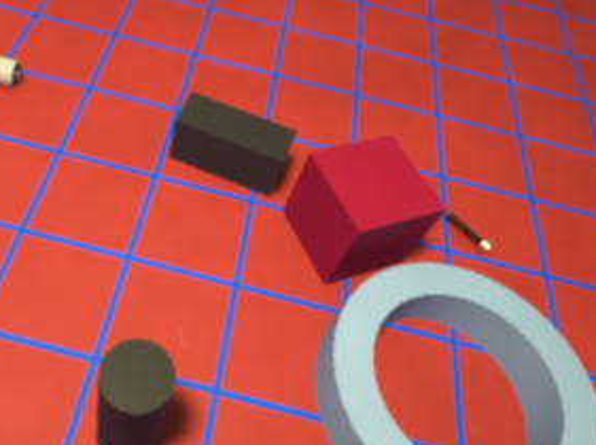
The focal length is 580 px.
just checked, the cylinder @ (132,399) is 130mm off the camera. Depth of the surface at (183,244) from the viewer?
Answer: 219mm.
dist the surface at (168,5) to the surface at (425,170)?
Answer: 157mm.
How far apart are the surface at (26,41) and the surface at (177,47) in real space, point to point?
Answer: 73mm.
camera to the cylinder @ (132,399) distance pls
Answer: 130mm.
